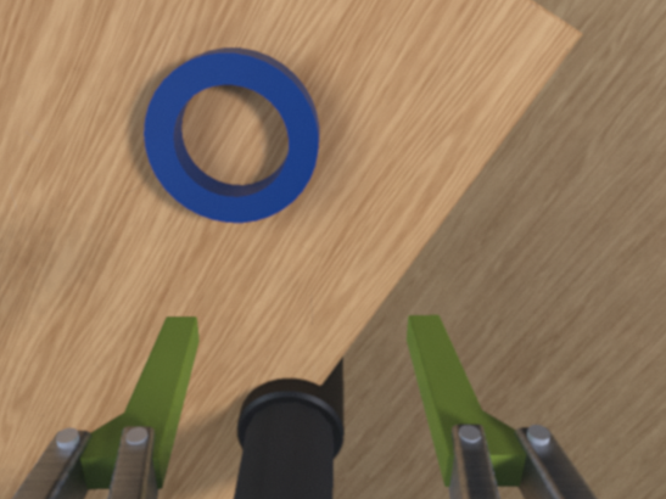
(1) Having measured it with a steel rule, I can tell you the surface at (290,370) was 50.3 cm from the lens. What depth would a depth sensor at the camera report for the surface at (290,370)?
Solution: 50.3 cm
